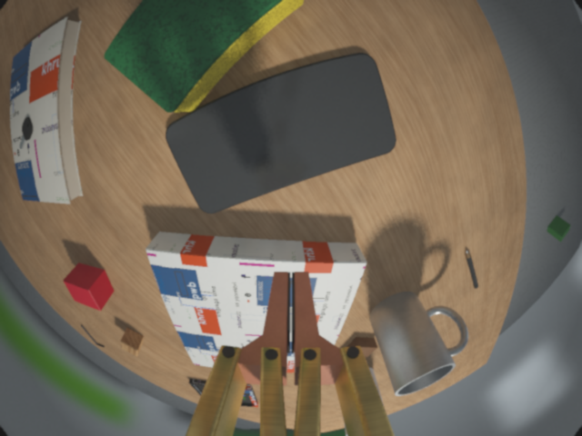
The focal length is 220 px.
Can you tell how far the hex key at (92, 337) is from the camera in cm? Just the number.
27.4
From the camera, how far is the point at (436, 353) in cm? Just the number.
14.5
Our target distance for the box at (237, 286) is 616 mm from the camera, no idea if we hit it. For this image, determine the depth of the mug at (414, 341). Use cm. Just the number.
16.5
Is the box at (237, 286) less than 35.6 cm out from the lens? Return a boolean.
true
